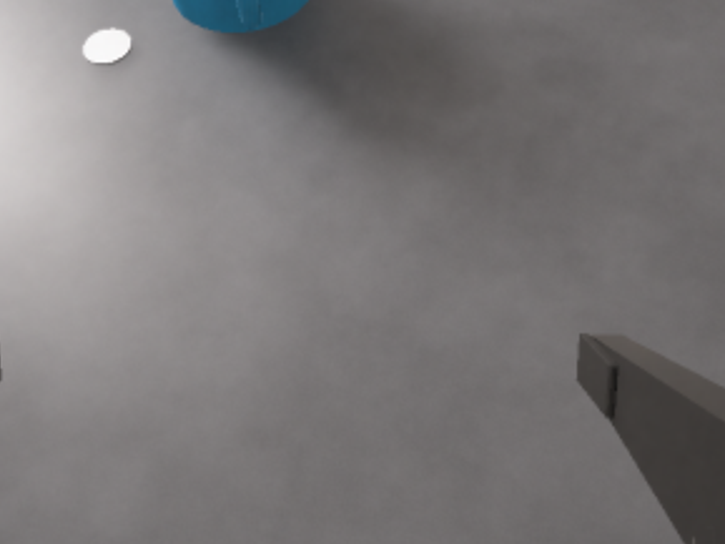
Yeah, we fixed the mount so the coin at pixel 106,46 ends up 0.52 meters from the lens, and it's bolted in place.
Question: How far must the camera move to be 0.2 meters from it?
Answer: 0.32 meters.

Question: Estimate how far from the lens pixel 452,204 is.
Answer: 0.443 meters.

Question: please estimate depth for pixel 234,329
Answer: 0.409 meters.

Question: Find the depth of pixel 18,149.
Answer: 0.48 meters.

